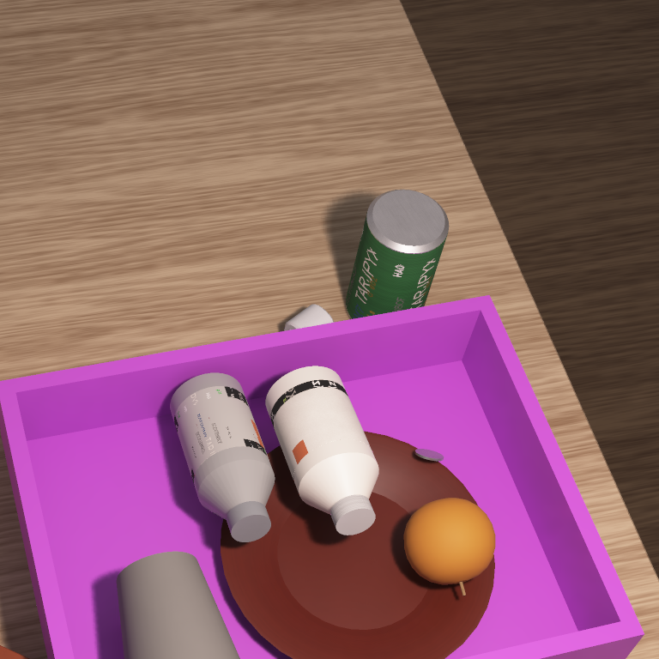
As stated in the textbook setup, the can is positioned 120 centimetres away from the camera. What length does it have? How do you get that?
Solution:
Distance ≈ 120.0 cm (given)
Endpoints: (385, 312), (415, 191)
Size in pixels = √((415 − 385)² + (312 − 191)²) = 125 px
Focal length ≈ 1450 px
Real size = distance × size in pixels ÷ focal length = 120.0 × 125 ÷ 1450 = 10.3 cm
